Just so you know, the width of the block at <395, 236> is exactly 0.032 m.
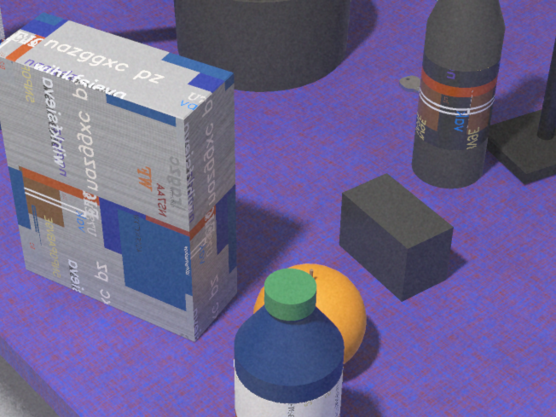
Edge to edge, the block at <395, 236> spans 0.032 m.
